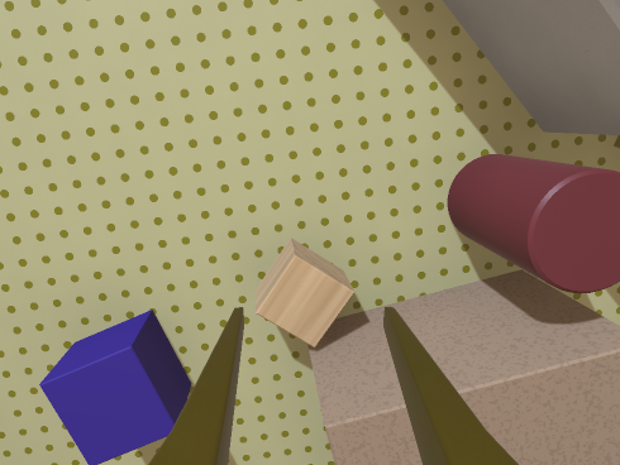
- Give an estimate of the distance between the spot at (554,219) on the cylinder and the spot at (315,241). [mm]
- 107 mm
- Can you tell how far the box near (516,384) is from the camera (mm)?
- 169 mm
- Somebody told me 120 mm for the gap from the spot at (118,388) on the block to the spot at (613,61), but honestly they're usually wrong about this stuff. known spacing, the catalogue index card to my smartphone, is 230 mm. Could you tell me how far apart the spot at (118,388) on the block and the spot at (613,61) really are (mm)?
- 223 mm
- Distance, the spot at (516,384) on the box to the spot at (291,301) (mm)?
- 91 mm
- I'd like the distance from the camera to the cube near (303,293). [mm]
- 206 mm
